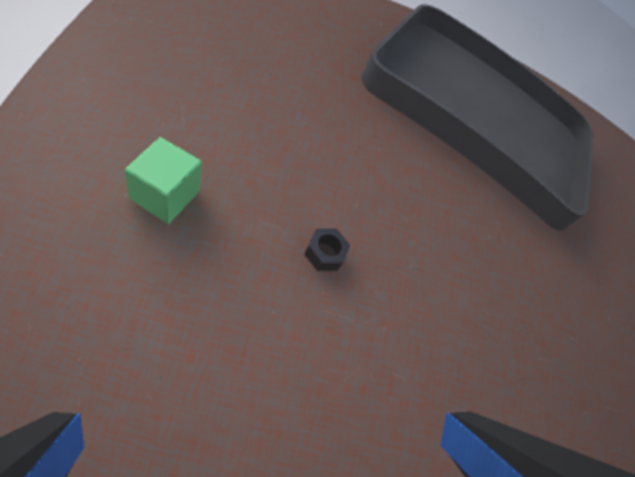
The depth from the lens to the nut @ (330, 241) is 0.31 m.
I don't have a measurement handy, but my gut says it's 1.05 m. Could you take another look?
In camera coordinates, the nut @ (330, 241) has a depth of 0.31 m.
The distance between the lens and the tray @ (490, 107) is 0.46 m.
